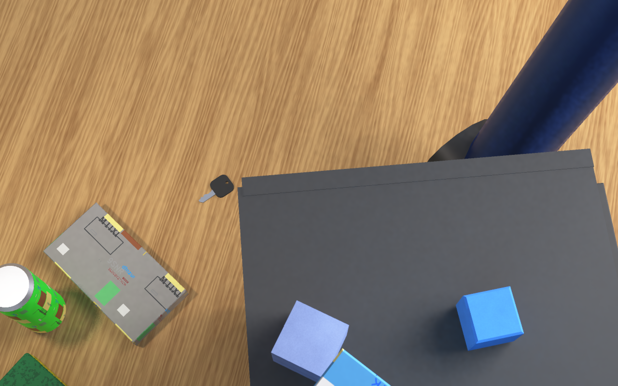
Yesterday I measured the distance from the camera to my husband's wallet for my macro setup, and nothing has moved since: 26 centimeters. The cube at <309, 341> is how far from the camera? 53.9 centimeters
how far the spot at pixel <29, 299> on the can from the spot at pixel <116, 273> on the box 13.7 centimeters
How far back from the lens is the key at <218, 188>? 106.8 centimeters
